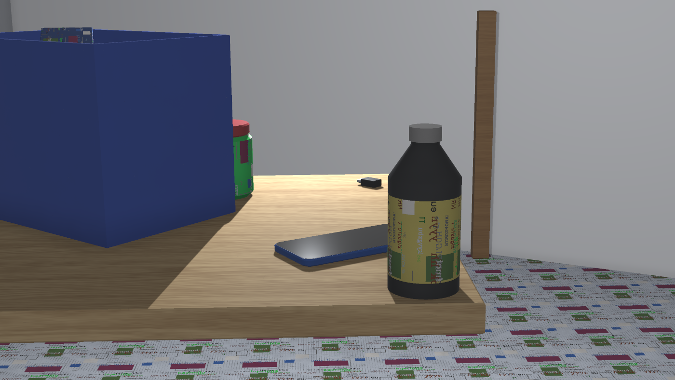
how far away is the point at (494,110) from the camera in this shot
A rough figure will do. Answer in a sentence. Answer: Its depth is about 383 cm.
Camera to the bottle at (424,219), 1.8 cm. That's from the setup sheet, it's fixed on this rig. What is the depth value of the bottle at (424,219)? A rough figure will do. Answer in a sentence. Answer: Roughly 81 cm. The 1.8 cm figure must have the wrong number or unit.
